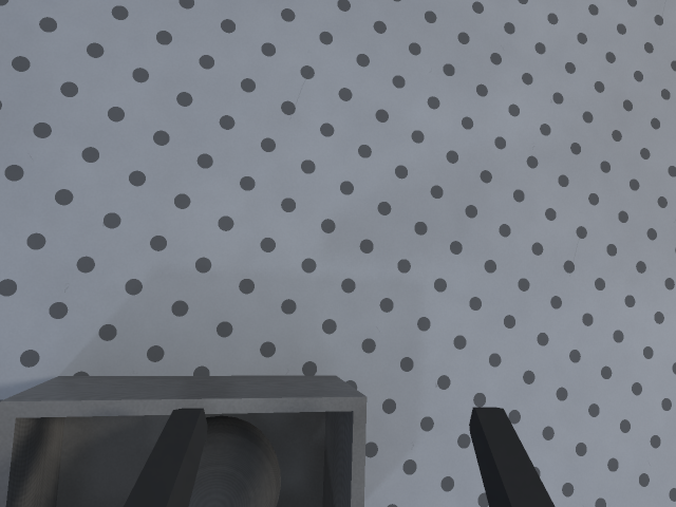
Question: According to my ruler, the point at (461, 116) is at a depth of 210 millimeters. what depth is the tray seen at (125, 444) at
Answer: approx. 162 millimeters

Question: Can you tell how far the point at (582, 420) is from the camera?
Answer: approx. 208 millimeters

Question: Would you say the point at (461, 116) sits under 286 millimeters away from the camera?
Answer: yes

